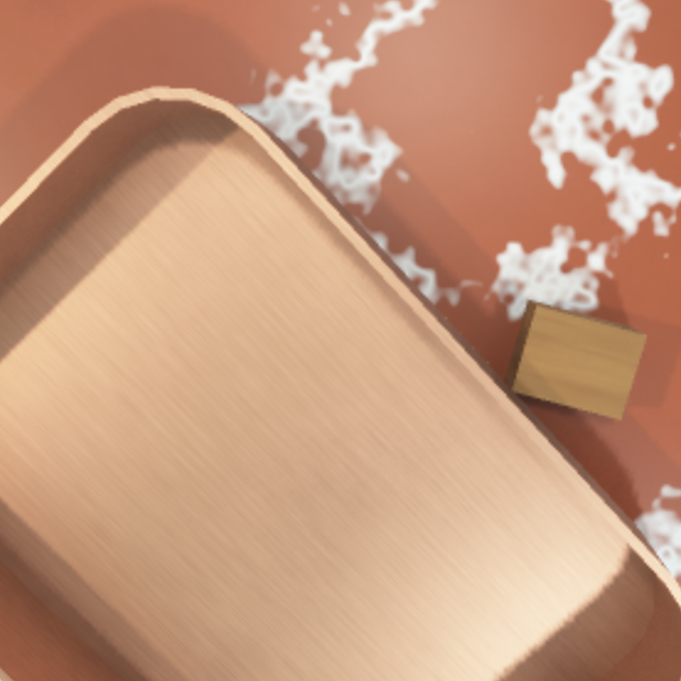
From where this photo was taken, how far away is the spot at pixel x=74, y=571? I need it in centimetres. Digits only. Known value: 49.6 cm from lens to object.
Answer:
49.6
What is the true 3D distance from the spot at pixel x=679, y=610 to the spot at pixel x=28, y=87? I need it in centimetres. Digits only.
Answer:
35.3
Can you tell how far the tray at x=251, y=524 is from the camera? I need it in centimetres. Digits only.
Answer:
48.7
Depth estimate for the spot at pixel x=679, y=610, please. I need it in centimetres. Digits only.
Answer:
41.9
